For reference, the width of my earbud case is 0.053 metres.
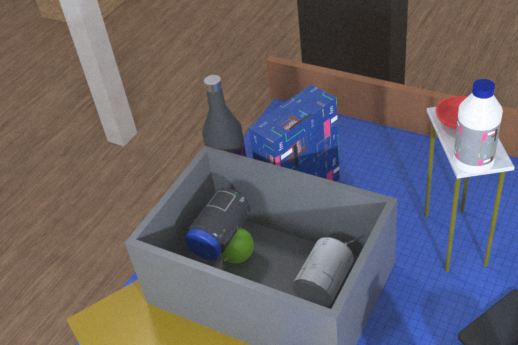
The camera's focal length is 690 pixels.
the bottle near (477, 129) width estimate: 0.06 metres.
